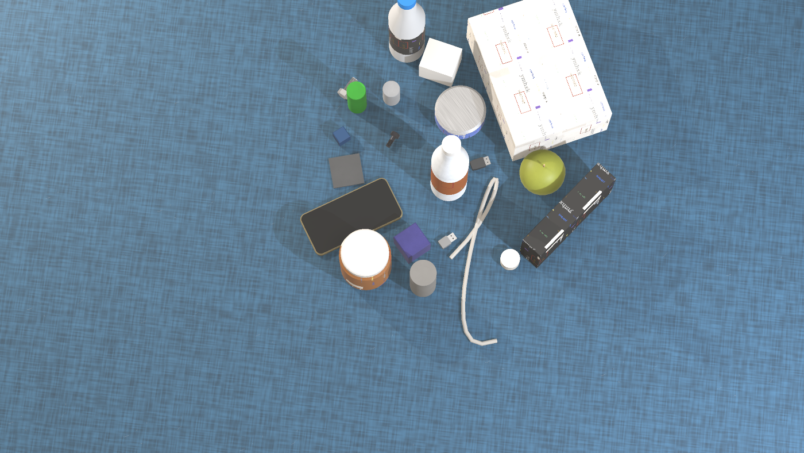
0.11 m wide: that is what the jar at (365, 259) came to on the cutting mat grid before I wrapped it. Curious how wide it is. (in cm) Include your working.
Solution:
Actual size = 11.0 cm, as given
Answer: 11.0 cm
